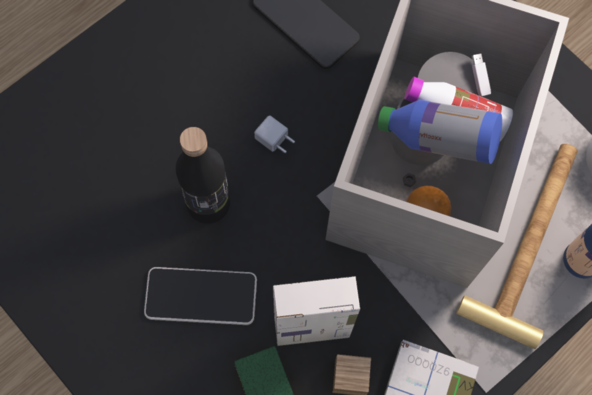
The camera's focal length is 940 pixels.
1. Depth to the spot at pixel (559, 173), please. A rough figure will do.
approximately 128 centimetres
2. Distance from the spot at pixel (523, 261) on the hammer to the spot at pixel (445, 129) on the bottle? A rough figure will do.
approximately 25 centimetres
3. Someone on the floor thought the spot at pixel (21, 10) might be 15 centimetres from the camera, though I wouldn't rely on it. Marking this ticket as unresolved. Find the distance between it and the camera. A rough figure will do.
approximately 234 centimetres
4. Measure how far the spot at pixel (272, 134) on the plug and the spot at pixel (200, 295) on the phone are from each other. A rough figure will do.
approximately 24 centimetres
